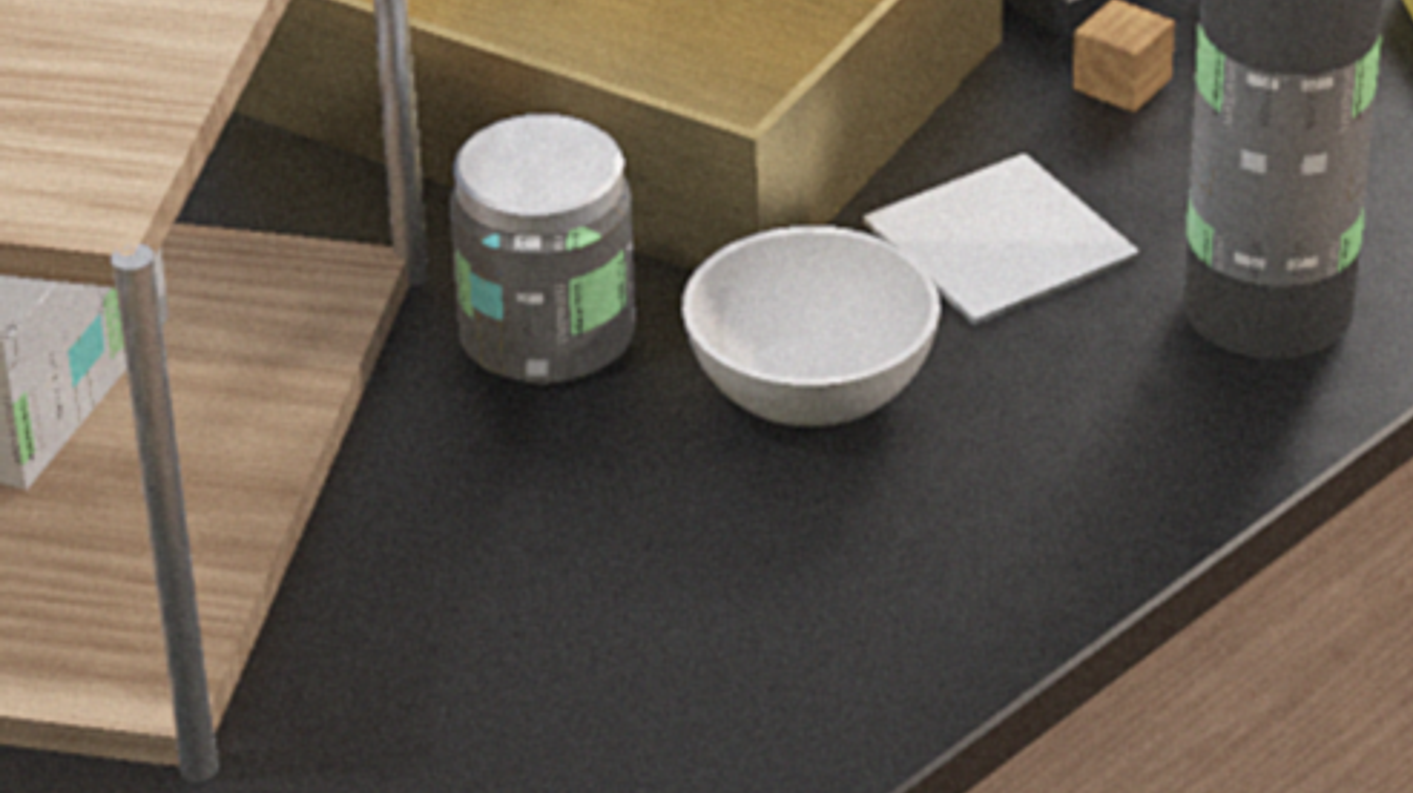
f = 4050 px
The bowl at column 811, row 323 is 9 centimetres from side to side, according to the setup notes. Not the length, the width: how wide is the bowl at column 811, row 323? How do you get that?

True size ≈ 9.0 cm, as given
No estimate is needed, so the answer is 9.0 cm.
